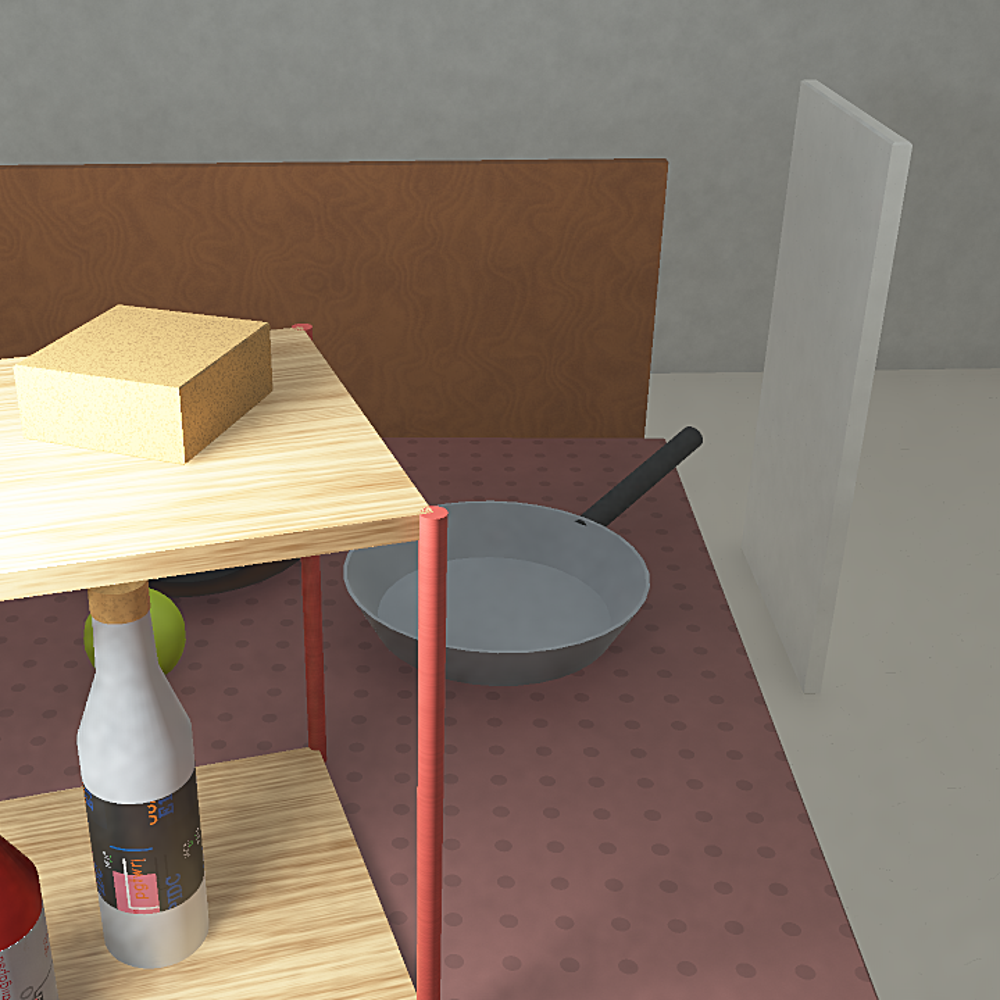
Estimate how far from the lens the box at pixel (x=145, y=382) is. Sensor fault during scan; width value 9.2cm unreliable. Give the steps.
True span ≈ 12.4 cm
Edge pixels: (14, 368), (263, 398)
Span in the image = √((263 - 14)² + (398 - 368)²) = 251 px
Focal length ≈ 1330 px
Depth = focal length · true span / span in the image = 1330 · 12.4 / 251 = 65.7 cm
